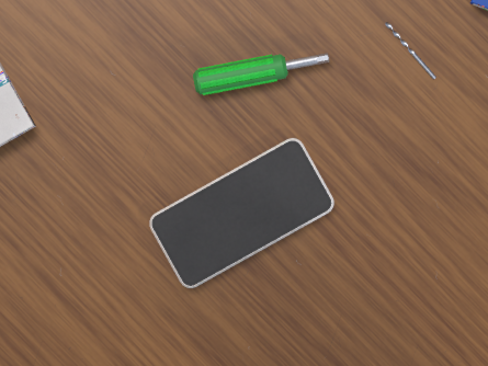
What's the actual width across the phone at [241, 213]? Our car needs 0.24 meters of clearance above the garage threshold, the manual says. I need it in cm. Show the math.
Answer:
Depth ≈ 315.0 cm
Opposite edges: (221, 176), (261, 249)
Apparent size = √((261 − 221)² + (249 − 176)²) = 83 px
Focal length ≈ 3780 px
Real size = depth × apparent size / focal length = 315.0 × 83 / 3780 = 6.9 cm
